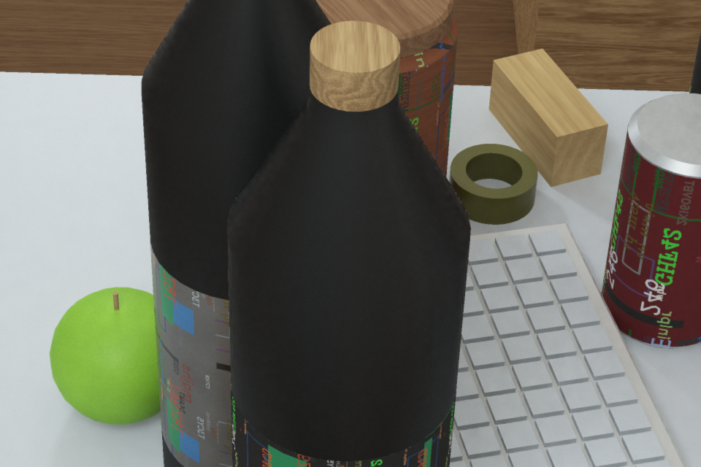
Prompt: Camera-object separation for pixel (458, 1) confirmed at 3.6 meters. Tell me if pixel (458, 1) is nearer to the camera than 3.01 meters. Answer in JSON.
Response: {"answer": false}

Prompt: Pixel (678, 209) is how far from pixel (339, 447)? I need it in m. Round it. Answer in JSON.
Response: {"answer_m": 0.36}

